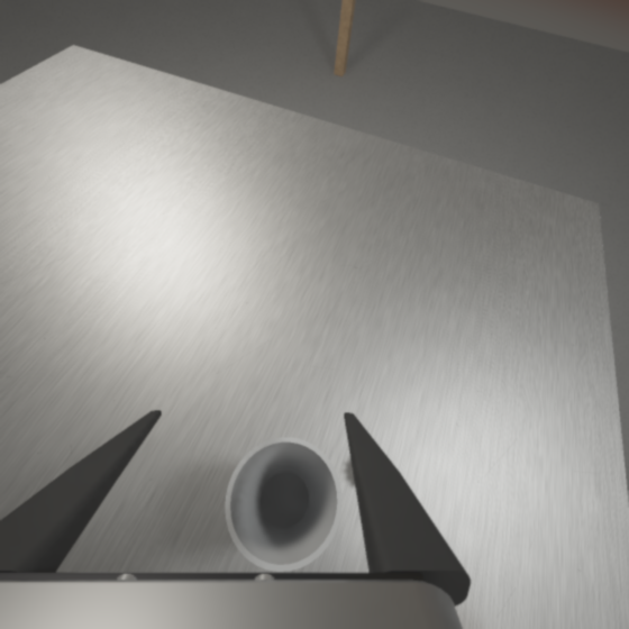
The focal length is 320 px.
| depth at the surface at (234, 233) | 0.449m |
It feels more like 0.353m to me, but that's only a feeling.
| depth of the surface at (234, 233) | 0.449m |
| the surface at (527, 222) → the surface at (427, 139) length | 1.926m |
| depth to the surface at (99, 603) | 0.073m |
